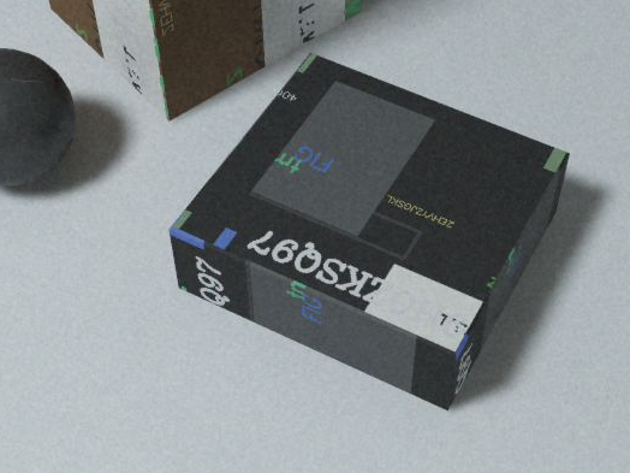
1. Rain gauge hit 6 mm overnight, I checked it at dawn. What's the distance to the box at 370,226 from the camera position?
320 mm
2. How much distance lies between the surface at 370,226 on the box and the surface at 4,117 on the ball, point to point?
106 mm
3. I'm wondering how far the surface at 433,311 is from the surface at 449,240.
23 mm
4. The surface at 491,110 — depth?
386 mm
